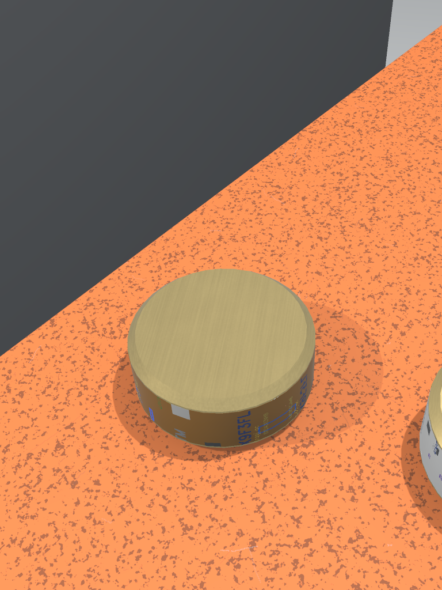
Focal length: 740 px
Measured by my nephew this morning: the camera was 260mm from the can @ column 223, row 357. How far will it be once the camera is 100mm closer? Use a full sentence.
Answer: That would be 160mm.
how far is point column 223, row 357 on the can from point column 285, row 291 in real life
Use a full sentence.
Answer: Taking depth into account, point column 223, row 357 on the can and point column 285, row 291 are 40mm apart.
